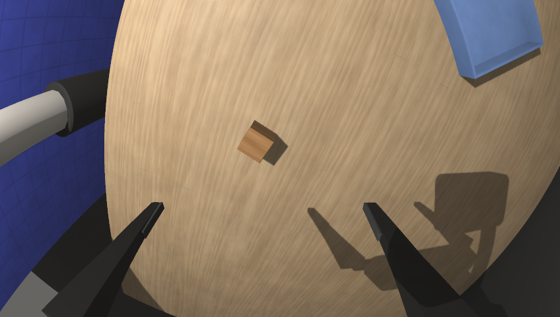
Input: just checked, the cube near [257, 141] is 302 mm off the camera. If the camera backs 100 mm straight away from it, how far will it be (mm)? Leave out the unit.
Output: 402
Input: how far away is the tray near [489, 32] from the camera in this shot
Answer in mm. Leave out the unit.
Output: 235
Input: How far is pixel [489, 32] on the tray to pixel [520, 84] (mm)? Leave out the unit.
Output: 123
